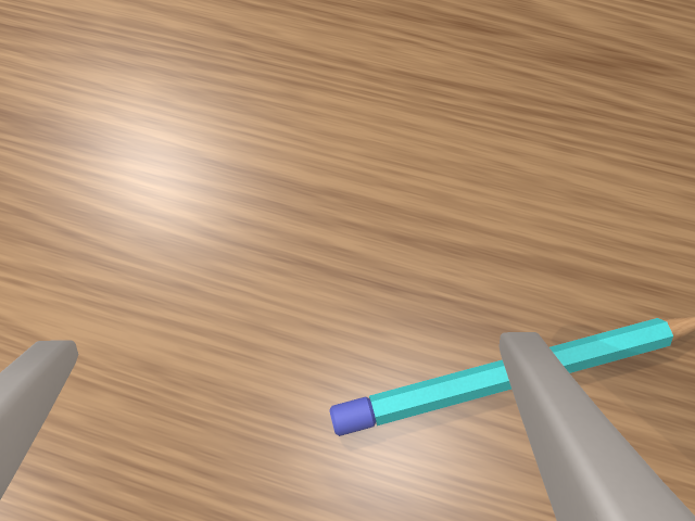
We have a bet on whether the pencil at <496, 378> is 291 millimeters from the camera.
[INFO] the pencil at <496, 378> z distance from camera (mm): 171
